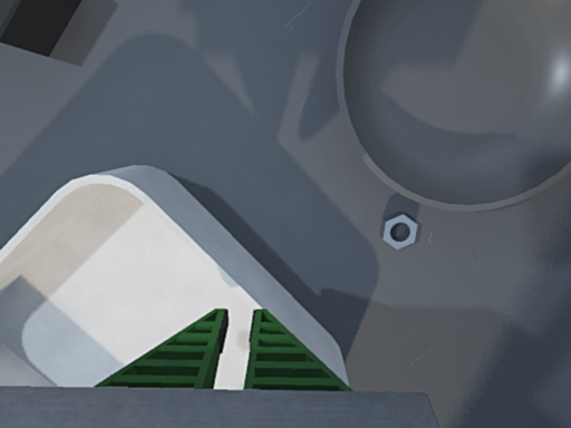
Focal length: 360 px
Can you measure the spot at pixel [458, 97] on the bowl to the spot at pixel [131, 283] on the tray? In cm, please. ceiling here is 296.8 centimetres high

19.2 centimetres

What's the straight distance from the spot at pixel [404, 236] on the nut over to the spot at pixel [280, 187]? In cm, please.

6.9 centimetres

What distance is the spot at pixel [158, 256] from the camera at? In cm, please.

19.3 centimetres

